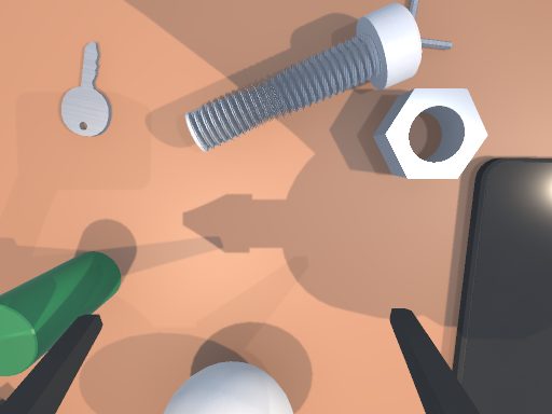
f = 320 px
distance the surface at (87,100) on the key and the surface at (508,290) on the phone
Approximately 9.2in
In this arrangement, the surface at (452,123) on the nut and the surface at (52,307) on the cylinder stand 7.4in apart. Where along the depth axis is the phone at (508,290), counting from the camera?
Approximately 6.5in
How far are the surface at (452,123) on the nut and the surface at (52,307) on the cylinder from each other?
7.4in
